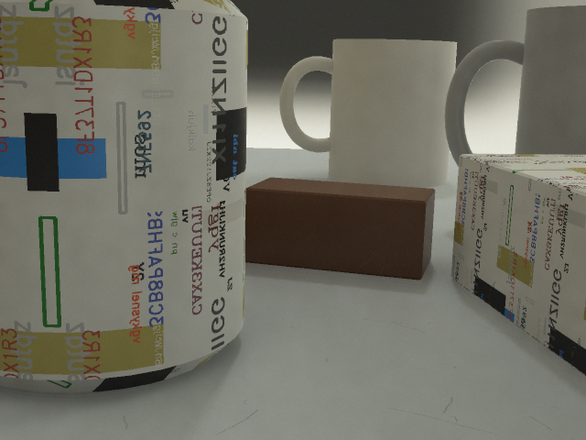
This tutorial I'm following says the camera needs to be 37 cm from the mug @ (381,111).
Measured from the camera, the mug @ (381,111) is 51 cm away.
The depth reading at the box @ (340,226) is 30 cm.
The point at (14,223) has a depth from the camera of 18 cm.
